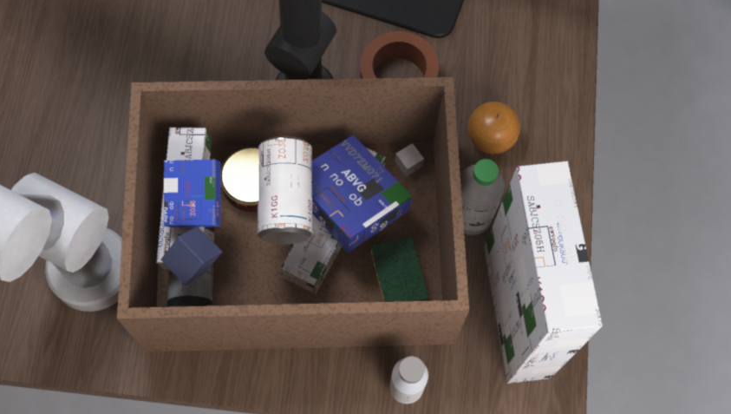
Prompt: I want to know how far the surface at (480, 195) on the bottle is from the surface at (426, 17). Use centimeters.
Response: 34.8

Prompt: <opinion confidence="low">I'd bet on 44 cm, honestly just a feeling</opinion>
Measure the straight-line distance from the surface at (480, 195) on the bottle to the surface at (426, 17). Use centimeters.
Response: 34.8

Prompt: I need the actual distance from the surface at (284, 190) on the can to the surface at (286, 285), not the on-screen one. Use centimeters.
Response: 17.2

